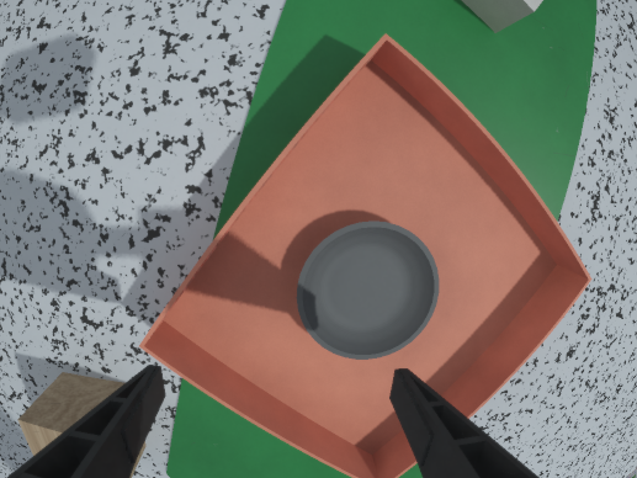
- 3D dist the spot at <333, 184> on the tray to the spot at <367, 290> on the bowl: 2.4 inches
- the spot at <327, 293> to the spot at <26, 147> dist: 8.2 inches
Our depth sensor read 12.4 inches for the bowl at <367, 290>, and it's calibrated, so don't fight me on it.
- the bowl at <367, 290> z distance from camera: 12.4 inches
